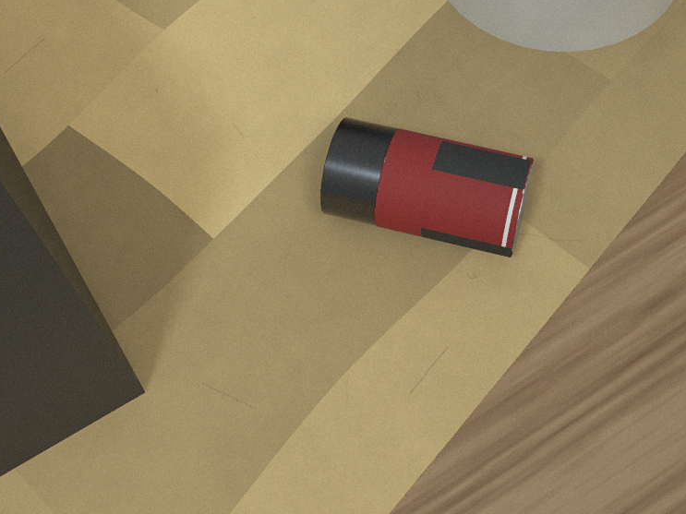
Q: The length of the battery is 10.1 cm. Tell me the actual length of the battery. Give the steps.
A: True span = 10.1 cm (as stated)
There's nothing to calculate: the length is 10.1 cm.
